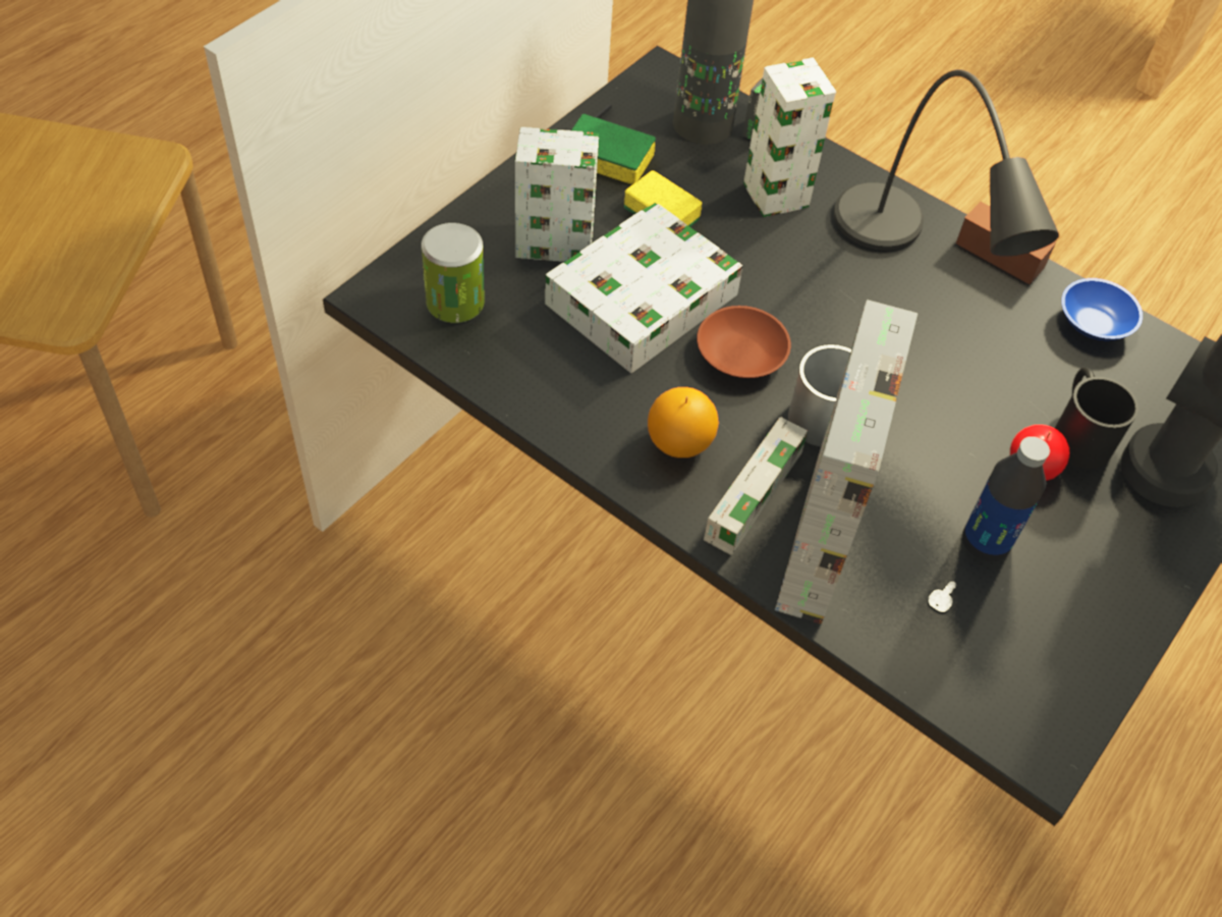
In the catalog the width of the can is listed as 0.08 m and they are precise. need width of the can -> 0.08 m
